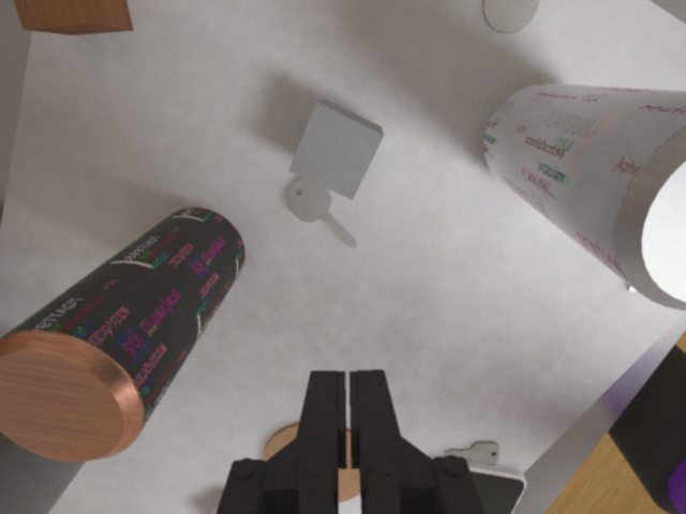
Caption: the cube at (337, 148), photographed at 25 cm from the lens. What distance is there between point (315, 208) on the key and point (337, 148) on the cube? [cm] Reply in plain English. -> Point (315, 208) on the key and point (337, 148) on the cube are 7 cm apart.
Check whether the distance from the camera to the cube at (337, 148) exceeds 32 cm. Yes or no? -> No
